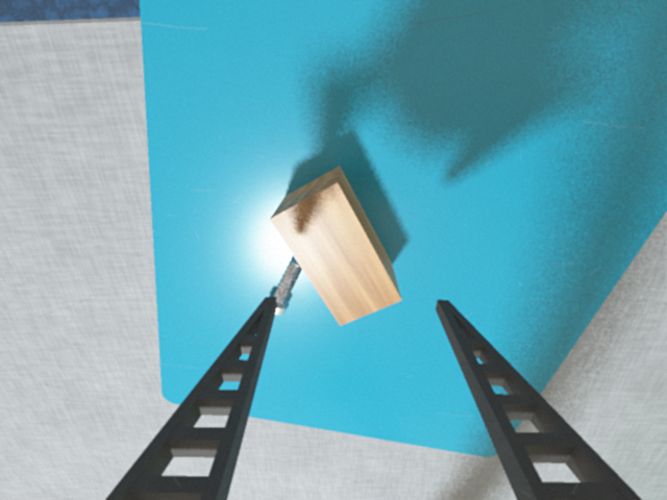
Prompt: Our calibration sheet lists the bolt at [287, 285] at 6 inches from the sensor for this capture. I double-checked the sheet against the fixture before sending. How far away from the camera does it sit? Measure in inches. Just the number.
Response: 6

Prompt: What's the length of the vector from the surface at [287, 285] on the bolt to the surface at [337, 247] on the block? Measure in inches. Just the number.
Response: 1.8

